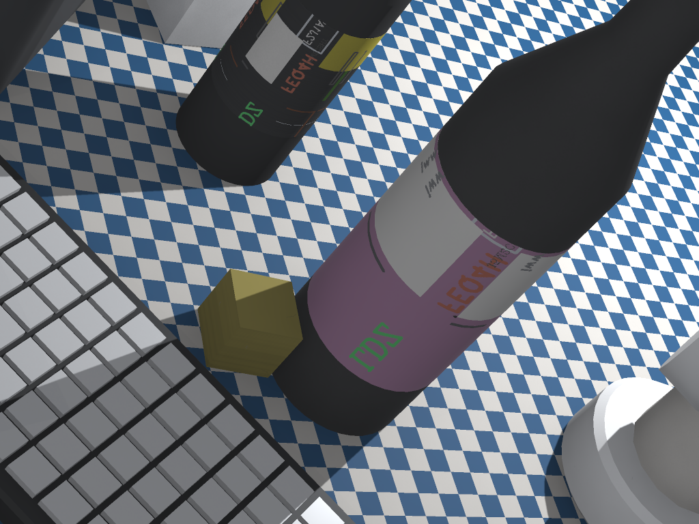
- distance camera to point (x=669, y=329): 0.976 metres.
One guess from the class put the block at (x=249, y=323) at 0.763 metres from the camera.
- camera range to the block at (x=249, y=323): 0.742 metres.
